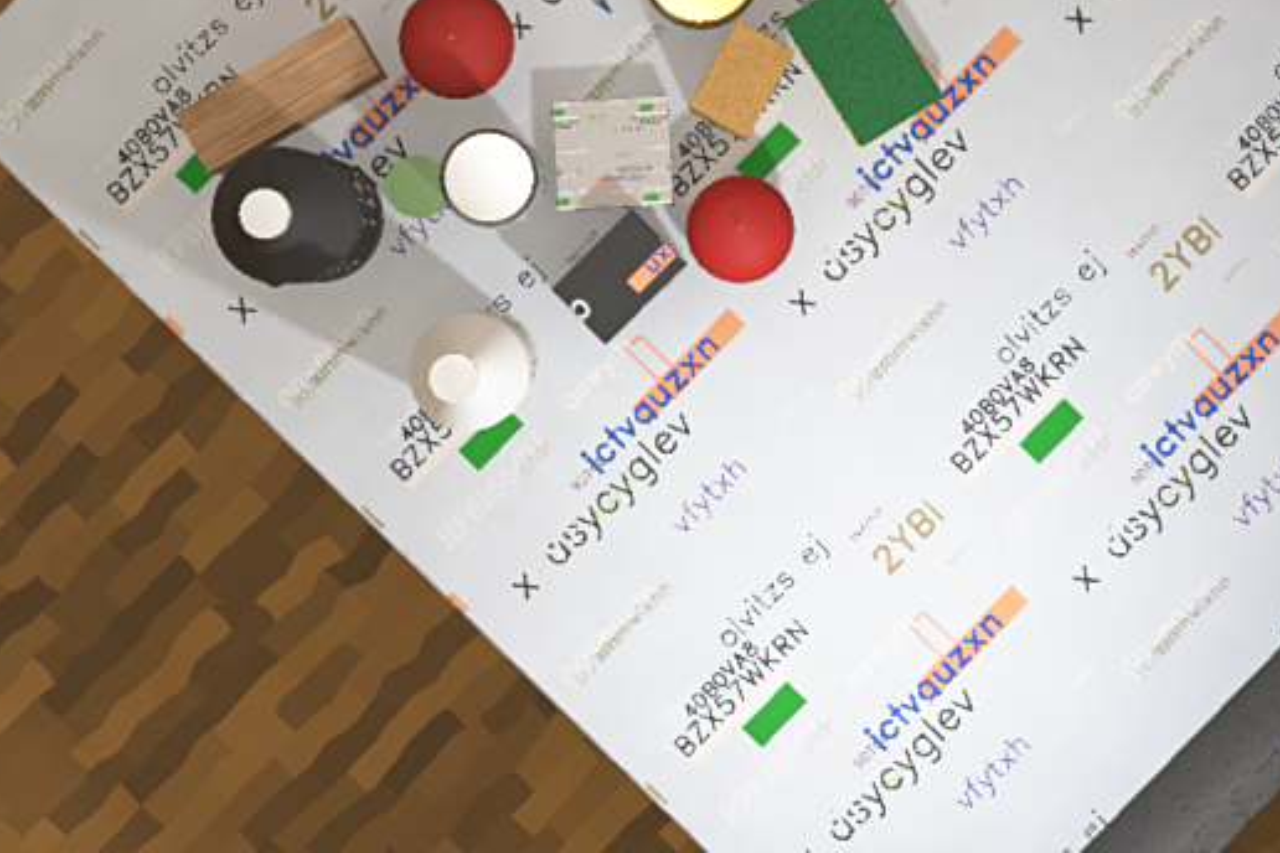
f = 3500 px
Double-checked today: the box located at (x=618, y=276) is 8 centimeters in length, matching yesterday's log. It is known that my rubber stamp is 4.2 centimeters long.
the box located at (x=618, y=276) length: 8 centimeters
